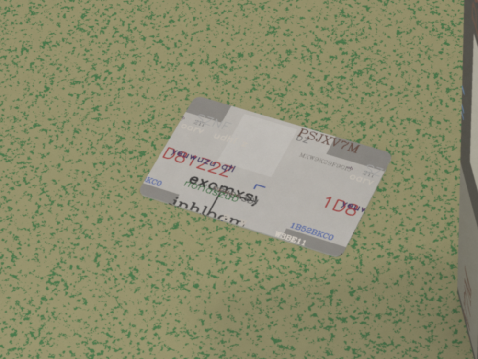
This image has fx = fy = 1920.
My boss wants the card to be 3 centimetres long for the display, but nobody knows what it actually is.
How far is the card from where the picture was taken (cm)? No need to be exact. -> 75
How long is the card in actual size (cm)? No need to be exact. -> 9
